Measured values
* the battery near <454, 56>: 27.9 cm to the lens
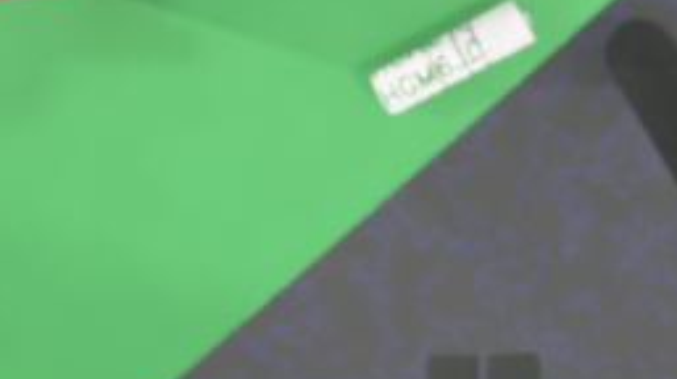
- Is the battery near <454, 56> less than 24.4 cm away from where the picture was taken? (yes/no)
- no
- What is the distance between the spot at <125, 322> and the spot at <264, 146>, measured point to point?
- 12.8 cm
